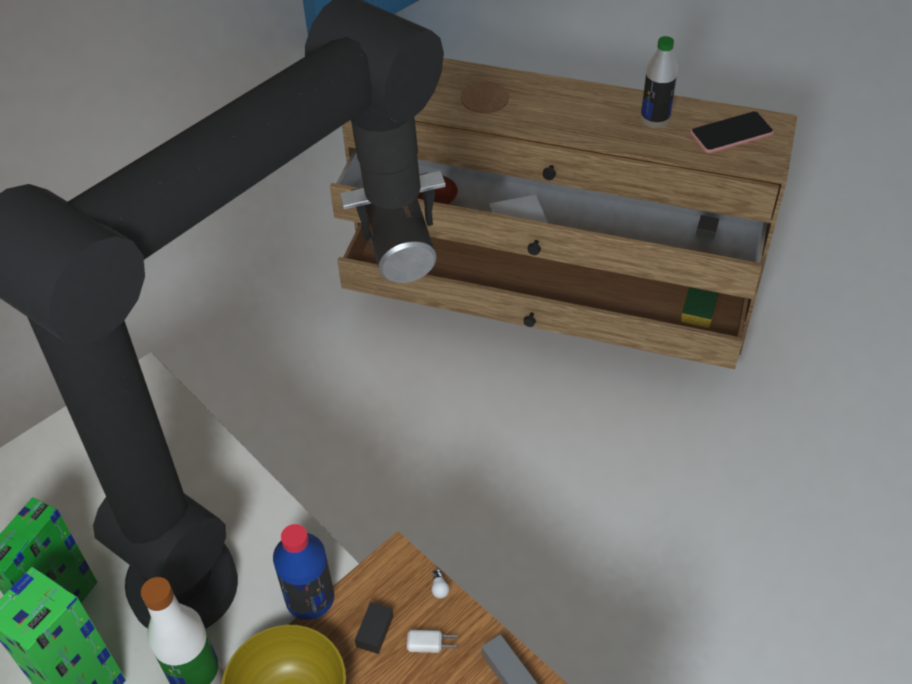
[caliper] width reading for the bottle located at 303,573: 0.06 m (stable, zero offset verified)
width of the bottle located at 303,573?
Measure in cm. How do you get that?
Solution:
Real size ≈ 6.0 cm (as stated)
No estimate is needed, so the answer is 6.0 cm.
